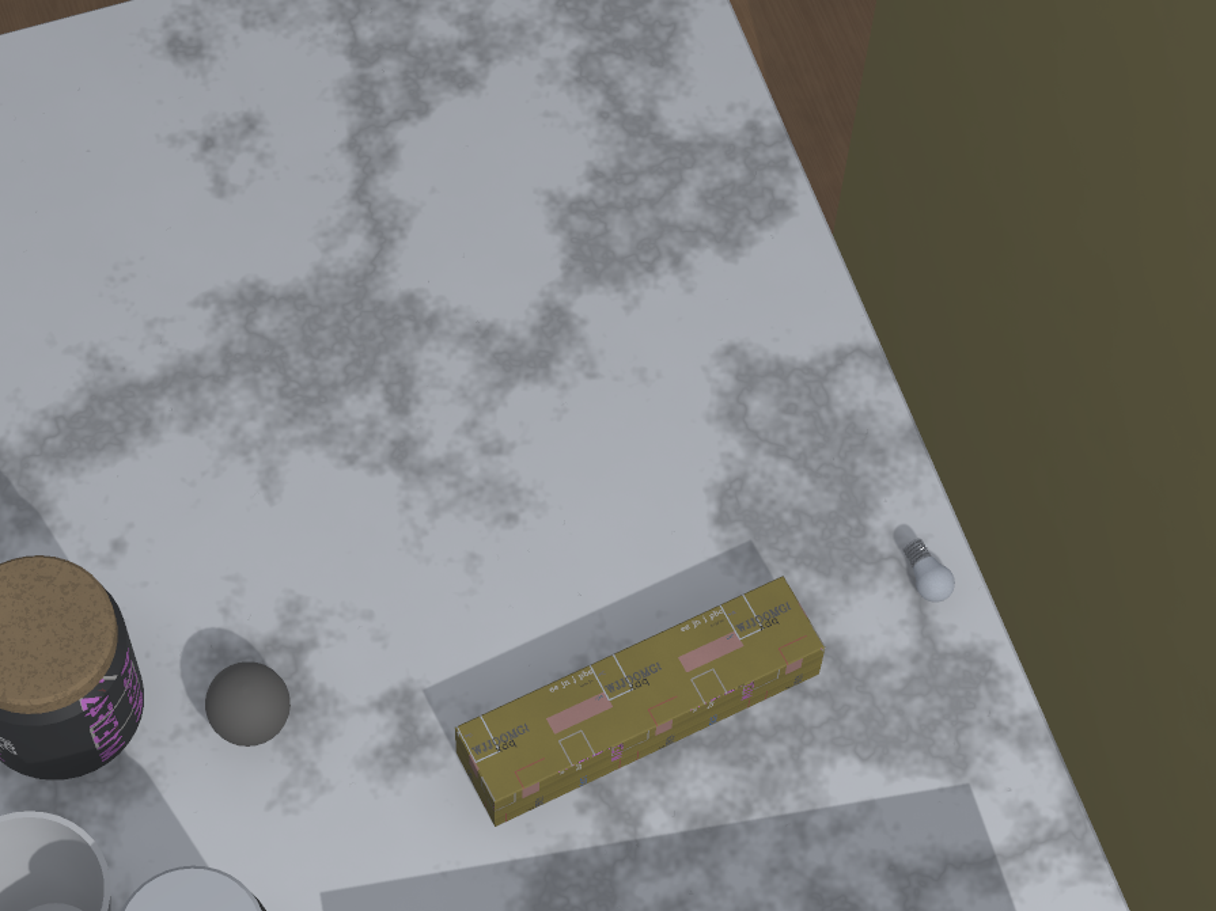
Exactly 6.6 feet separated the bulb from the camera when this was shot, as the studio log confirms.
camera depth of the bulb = 6.6 feet
